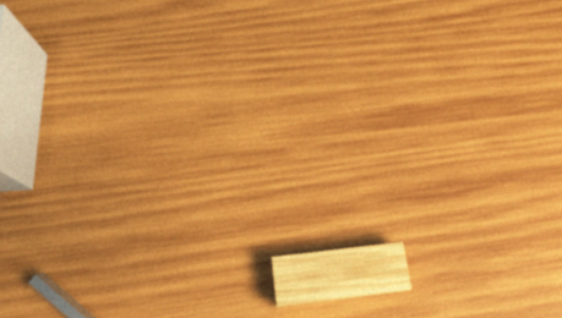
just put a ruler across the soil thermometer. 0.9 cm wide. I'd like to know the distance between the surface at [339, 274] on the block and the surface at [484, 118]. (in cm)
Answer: My estimate is 12.1 cm.
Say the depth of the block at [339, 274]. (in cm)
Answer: About 24.1 cm.
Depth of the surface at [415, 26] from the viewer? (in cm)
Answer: 30 cm or so.
